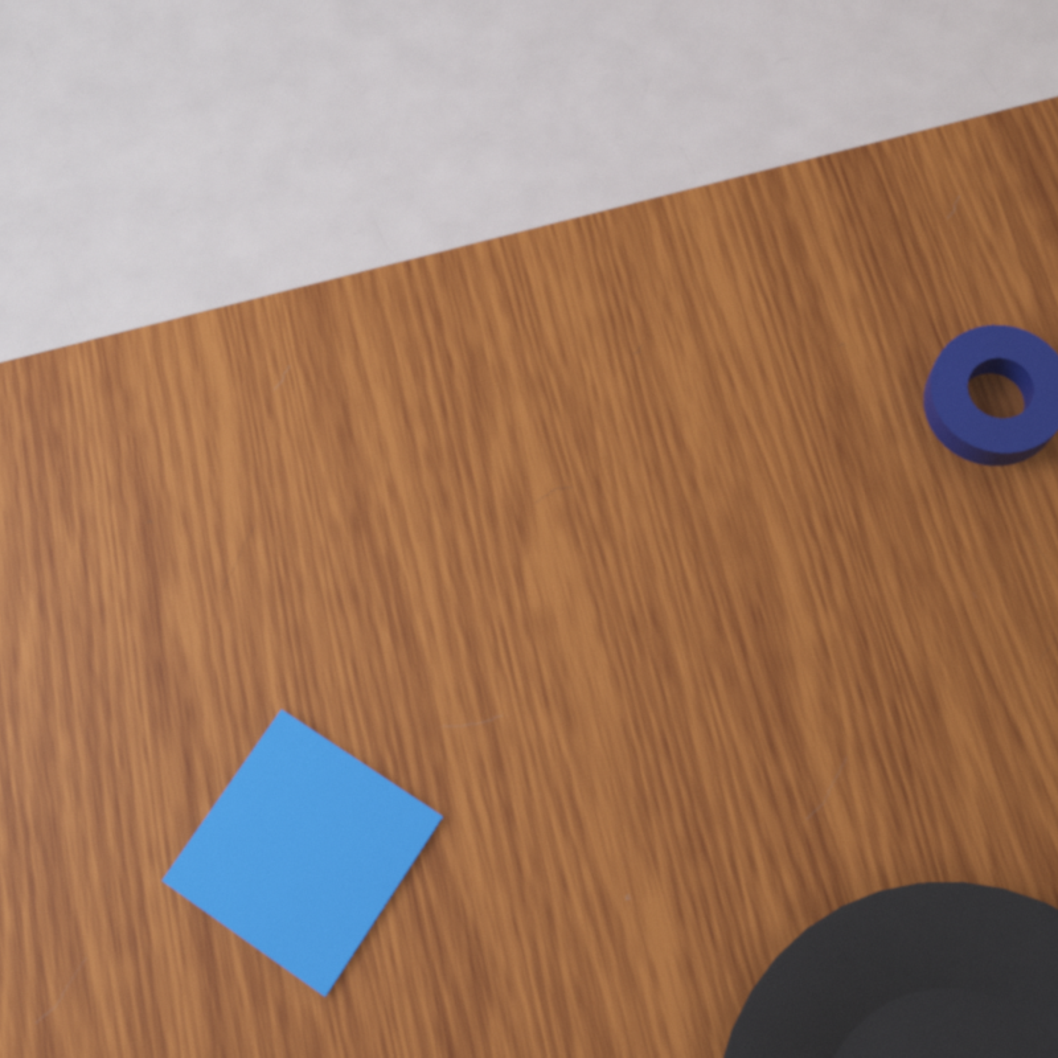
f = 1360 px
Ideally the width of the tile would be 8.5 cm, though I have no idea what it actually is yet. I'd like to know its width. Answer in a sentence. The tile has a width of 9.4 cm.
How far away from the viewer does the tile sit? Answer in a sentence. The distance between the lens and the tile is 63 cm.
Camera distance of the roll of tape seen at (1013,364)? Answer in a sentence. In camera coordinates, the roll of tape seen at (1013,364) has a depth of 66.9 cm.
